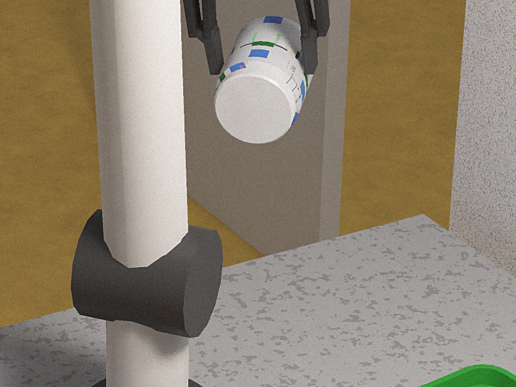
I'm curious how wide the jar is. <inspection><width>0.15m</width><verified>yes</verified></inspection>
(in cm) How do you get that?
Actual span = 15.0 cm (from the question)
Answer: 15.0 cm
